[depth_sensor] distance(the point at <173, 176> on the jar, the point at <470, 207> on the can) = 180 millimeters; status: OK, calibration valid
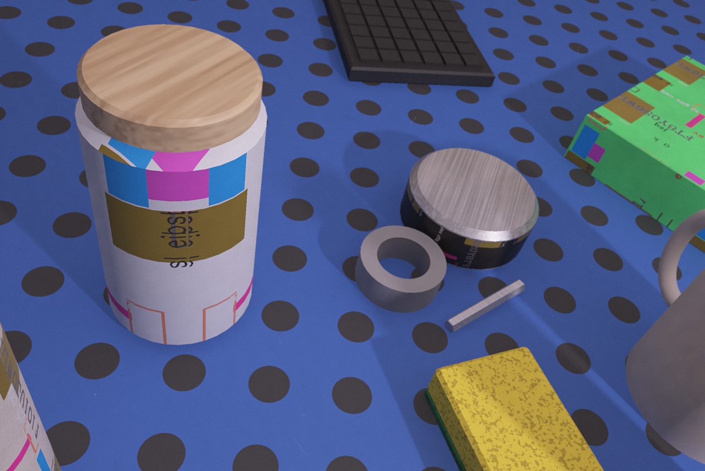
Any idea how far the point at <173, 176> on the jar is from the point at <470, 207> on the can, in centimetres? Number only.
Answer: 18
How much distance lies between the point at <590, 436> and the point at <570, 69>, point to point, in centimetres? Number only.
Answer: 34.7
